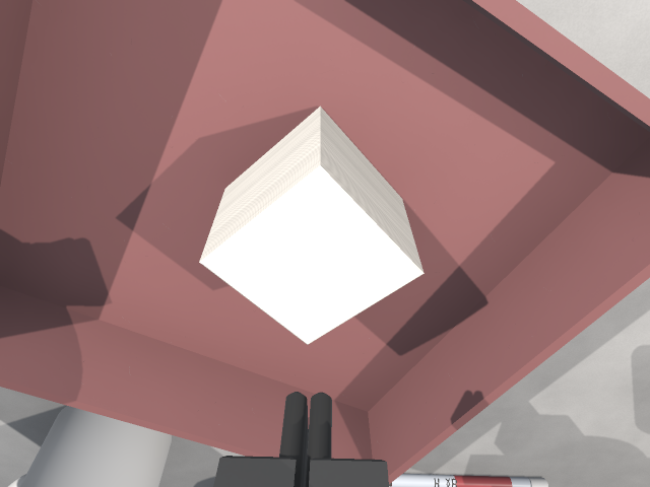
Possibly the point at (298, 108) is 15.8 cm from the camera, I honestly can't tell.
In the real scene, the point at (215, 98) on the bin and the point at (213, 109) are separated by 0.4 cm, point to point.
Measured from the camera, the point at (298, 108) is 18.4 cm away.
